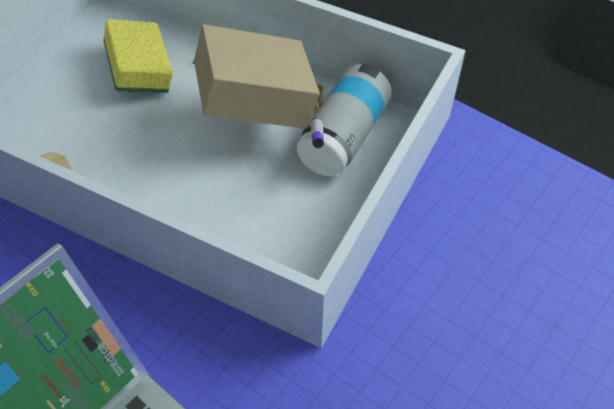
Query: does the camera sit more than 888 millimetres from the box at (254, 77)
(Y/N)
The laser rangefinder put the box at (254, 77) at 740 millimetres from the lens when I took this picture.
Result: N
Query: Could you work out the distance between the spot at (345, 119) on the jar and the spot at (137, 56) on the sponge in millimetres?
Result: 263 millimetres
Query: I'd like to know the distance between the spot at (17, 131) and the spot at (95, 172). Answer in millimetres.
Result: 117 millimetres
